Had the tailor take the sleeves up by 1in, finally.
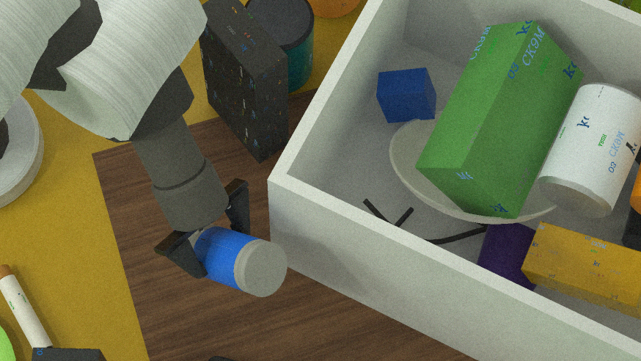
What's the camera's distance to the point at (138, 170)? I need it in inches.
~50.3in

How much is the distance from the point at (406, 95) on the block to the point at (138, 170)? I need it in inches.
~11.5in

